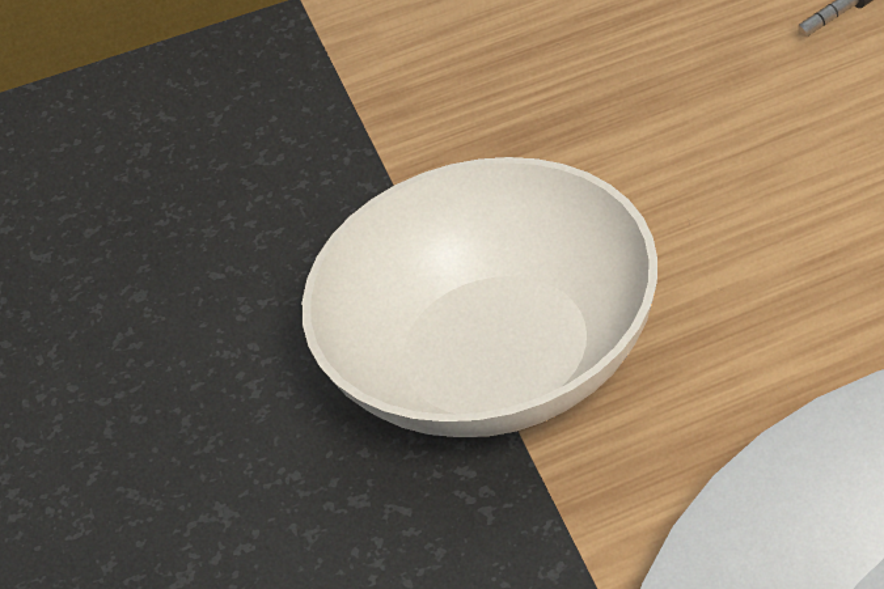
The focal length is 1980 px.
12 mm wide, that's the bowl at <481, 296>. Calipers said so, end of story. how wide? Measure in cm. Roughly 12 cm. The 12 mm figure must have the wrong number or unit.
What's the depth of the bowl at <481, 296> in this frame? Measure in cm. 71.4 cm, roughly.
